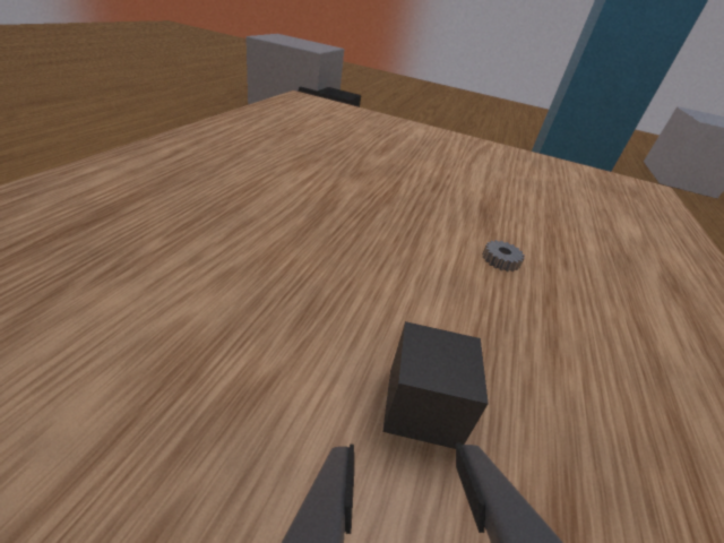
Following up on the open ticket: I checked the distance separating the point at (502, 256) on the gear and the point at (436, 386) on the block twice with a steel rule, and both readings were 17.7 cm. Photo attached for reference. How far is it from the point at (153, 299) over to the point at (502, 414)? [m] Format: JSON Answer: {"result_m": 0.206}
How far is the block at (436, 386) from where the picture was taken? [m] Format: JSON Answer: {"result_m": 0.16}
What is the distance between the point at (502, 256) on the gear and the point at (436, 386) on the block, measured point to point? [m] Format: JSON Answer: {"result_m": 0.177}
